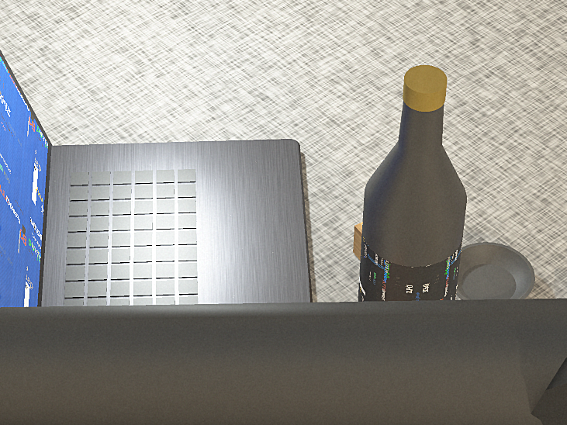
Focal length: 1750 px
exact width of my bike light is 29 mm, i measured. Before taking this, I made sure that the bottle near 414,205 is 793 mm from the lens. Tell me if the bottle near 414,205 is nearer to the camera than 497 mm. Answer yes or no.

no

